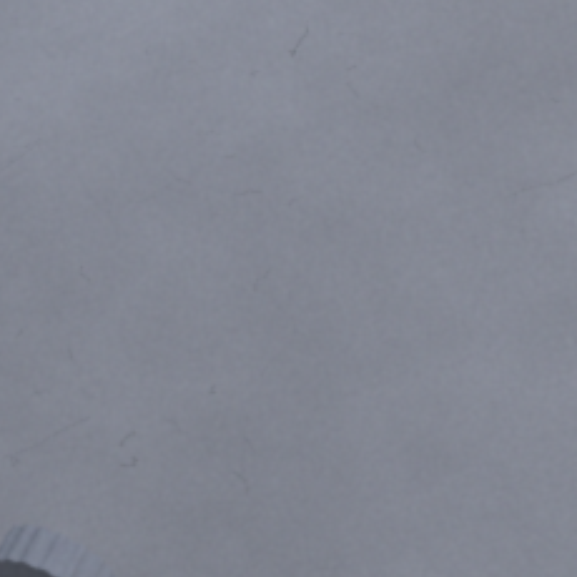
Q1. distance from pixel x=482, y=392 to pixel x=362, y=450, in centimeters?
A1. 2.5 cm

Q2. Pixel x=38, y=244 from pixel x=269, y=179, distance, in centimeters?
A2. 5.2 cm

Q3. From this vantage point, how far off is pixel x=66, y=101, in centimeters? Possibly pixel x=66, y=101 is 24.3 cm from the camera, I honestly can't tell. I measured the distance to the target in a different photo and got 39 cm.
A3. 24 cm

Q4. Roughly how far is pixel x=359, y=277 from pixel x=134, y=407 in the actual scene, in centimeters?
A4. 5.3 cm

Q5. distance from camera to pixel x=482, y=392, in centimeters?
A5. 17.8 cm

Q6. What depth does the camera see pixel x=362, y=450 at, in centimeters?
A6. 17 cm

